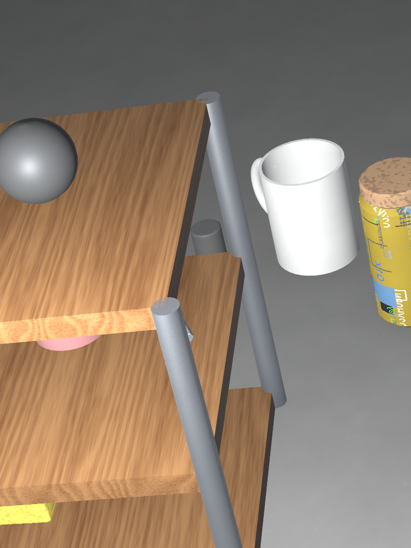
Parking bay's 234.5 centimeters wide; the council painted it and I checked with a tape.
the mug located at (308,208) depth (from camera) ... 153.4 centimeters
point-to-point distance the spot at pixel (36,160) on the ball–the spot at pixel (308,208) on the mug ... 44.4 centimeters
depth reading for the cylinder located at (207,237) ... 159.3 centimeters
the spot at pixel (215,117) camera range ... 126.4 centimeters
